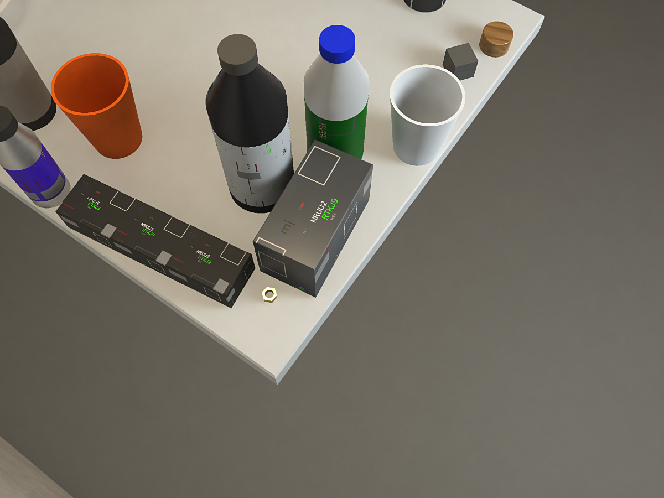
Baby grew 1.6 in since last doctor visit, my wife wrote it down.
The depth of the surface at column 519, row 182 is 61.5 in.
